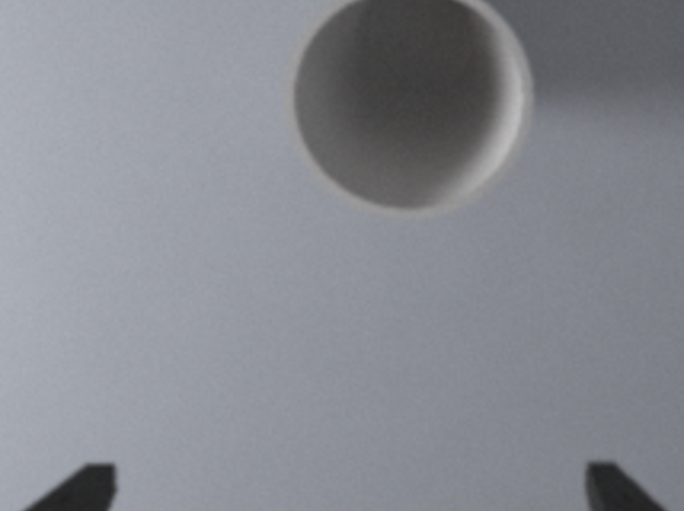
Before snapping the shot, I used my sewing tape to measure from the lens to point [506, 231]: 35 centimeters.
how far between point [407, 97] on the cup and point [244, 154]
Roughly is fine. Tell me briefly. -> Point [407, 97] on the cup and point [244, 154] are 6 centimeters apart.
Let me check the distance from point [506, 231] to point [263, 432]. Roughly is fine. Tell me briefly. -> Straight-line distance, point [506, 231] to point [263, 432]: 11 centimeters.
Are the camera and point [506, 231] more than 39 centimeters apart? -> no
